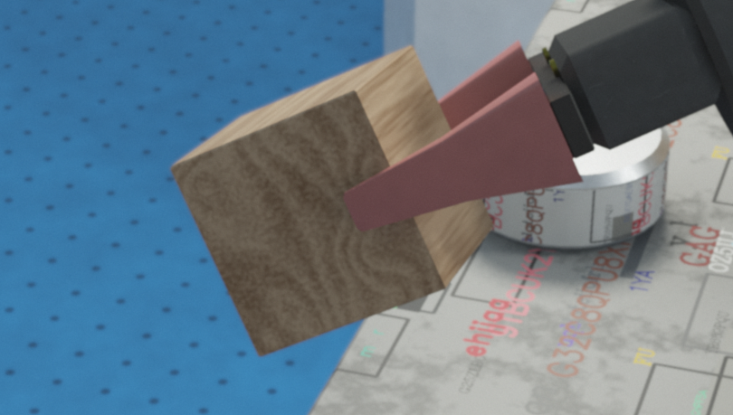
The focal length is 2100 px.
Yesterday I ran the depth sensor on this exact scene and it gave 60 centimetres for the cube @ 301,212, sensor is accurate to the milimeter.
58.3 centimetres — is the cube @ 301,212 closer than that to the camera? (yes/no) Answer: no
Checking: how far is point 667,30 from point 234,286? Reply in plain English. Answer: I get 14.4 centimetres.
